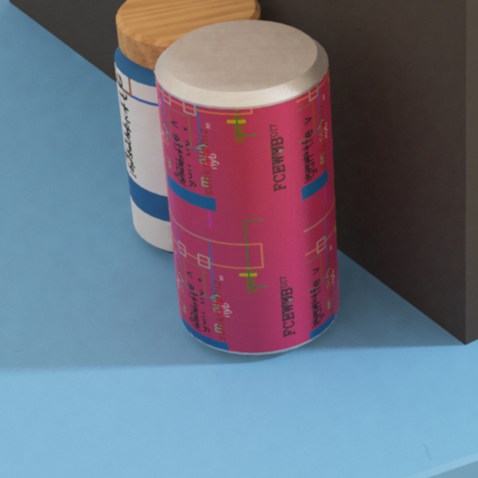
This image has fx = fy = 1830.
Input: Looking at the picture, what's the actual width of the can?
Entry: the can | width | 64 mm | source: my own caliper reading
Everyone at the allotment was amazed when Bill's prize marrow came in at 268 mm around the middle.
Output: 64 mm
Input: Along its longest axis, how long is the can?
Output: 133 mm
